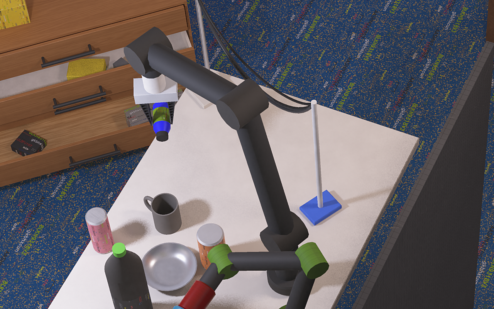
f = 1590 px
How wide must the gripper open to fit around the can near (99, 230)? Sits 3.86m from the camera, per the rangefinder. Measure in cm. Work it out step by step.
Depth = 386.0 cm (as stated)
Edges: (89, 233), (110, 227)
Apparent size = √((110 − 89)² + (233 − 227)²) = 22 px
Actual size = depth × apparent size / focal length = 386.0 × 22 / 1590 = 5.3 cm
